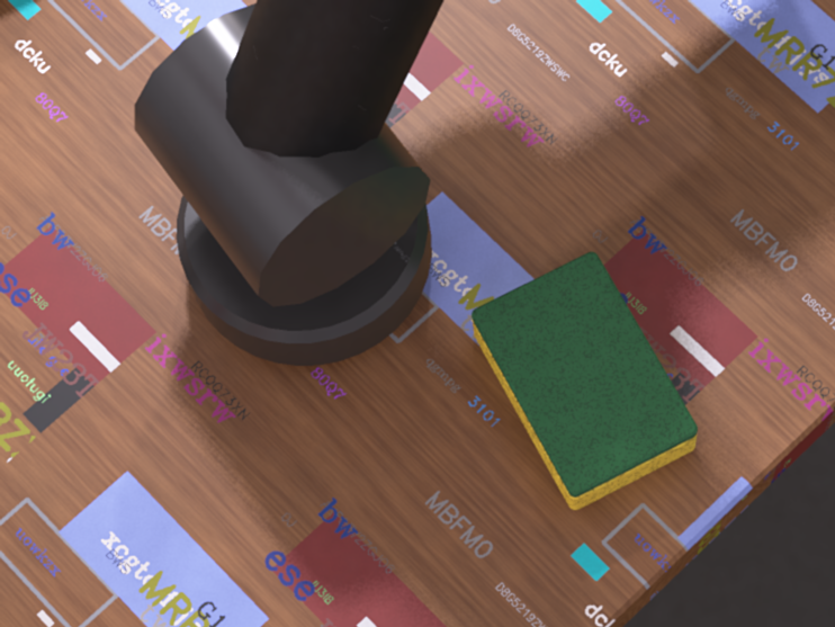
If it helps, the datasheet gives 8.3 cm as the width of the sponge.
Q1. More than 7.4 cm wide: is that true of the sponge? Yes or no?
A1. yes

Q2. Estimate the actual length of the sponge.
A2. 12.6 cm

